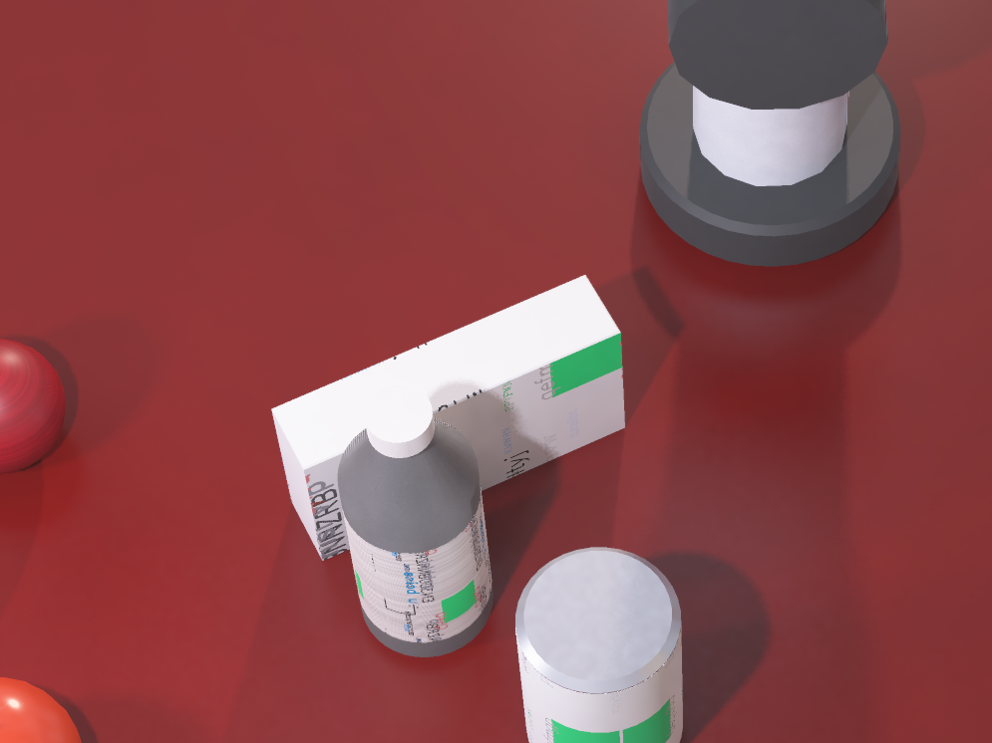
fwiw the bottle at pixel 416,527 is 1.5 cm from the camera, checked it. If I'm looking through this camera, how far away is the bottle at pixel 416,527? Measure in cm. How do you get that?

1.5 cm can't be right, so I'll go by the picture.
Real size ≈ 6.3 cm
Opposite edges: (346, 530), (483, 512)
Size in the image = √((483 − 346)² + (530 − 512)²) = 138 px
Focal length ≈ 3190 px
Distance from the camera = focal length × real size ÷ size in the image = 3190 × 6.3 ÷ 138 = 145.6 cm
